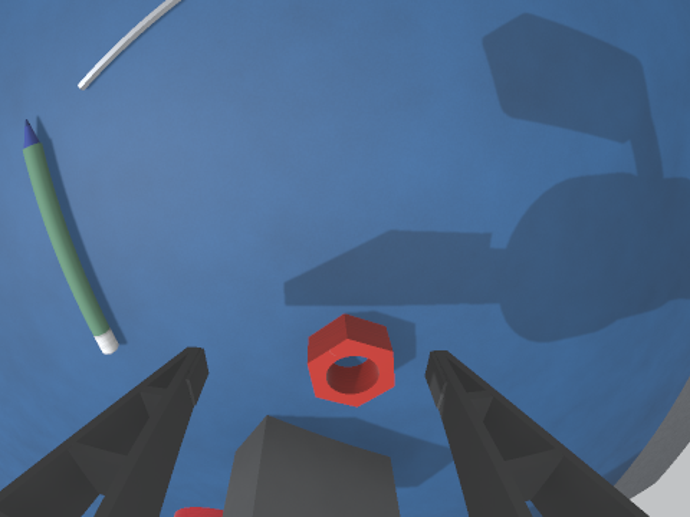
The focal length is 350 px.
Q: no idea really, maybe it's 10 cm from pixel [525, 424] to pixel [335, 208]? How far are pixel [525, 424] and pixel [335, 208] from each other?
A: 9 cm
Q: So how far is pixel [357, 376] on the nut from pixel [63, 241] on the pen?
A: 14 cm
